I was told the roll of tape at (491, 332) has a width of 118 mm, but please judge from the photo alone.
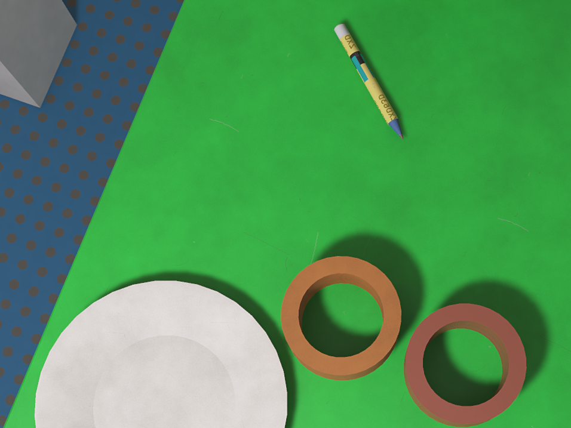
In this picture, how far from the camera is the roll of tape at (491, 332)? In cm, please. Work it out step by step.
Real span: about 10.7 cm
Opposite edges: (404, 365), (525, 365)
Span in pixels = 525 - 404 = 121 px
Focal length: about 1070 px
Depth = focal length * real span / span in pixels = 1070 * 10.7 / 121 = 94.6 cm
